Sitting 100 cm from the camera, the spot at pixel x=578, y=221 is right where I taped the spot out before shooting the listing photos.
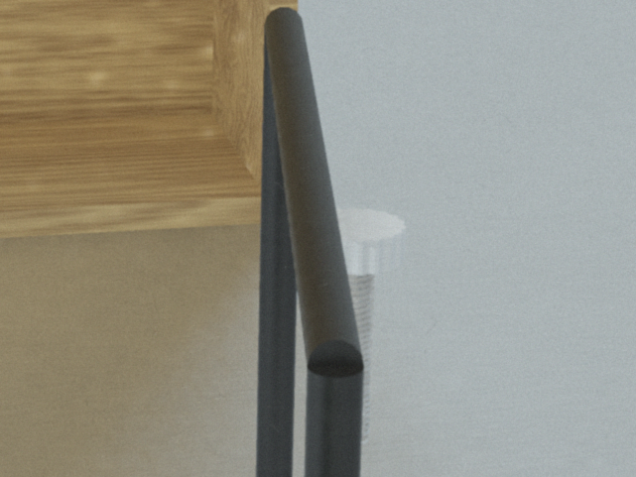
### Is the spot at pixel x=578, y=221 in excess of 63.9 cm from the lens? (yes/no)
yes

